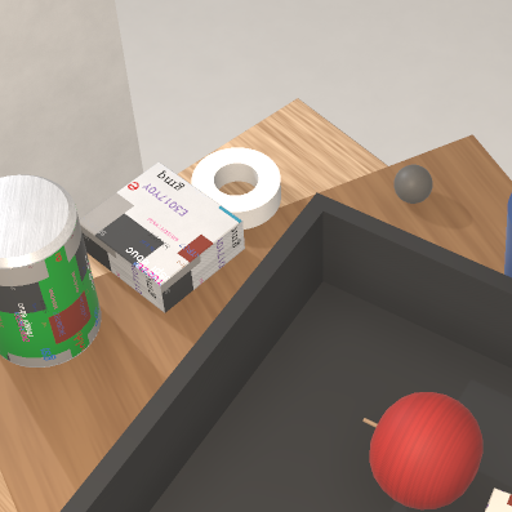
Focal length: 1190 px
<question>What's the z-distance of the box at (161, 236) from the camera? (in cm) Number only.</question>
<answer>80</answer>
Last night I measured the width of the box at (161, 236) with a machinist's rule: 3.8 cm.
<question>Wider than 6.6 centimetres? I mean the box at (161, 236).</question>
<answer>no</answer>
